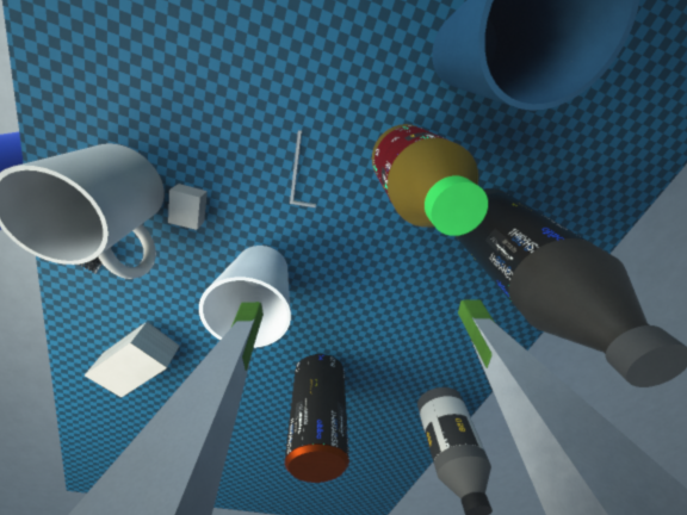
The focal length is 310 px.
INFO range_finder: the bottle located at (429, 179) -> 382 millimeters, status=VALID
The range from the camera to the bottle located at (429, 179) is 382 millimeters.
